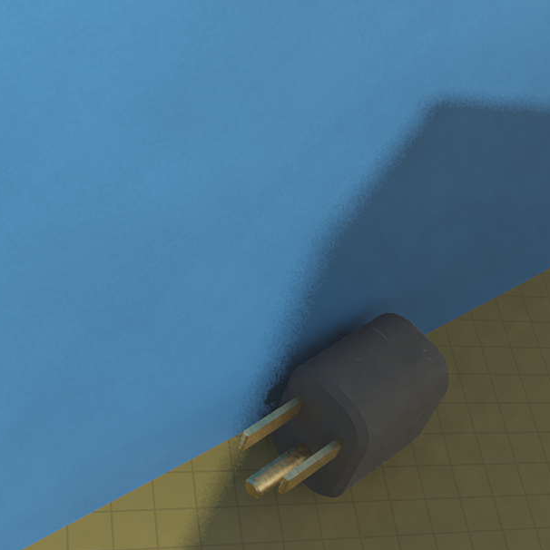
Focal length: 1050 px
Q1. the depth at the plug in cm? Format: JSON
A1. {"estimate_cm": 21.7}

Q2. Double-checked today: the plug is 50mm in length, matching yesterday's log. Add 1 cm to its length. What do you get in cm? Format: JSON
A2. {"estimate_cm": 6}

